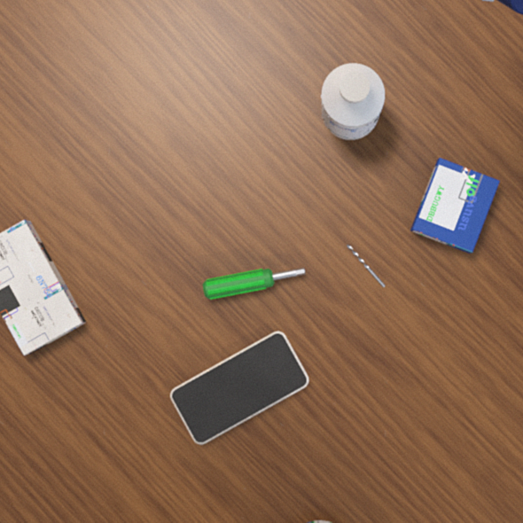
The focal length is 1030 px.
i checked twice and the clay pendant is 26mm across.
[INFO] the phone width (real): 70mm
